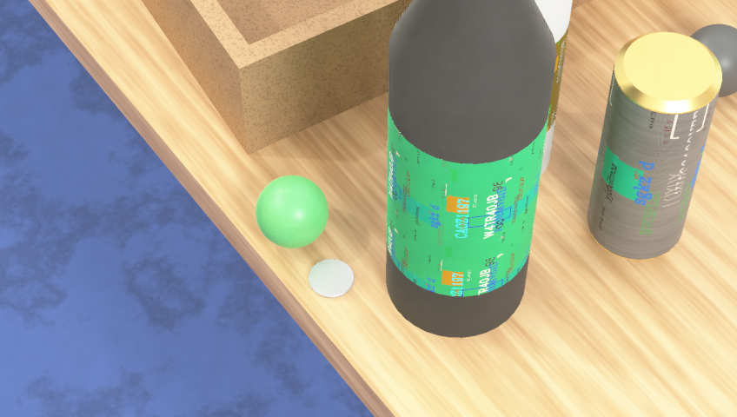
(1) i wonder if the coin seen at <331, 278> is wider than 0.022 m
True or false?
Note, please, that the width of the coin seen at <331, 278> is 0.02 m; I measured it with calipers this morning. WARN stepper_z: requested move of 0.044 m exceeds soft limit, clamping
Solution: false
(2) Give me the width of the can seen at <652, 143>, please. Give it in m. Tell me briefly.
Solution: 0.042 m
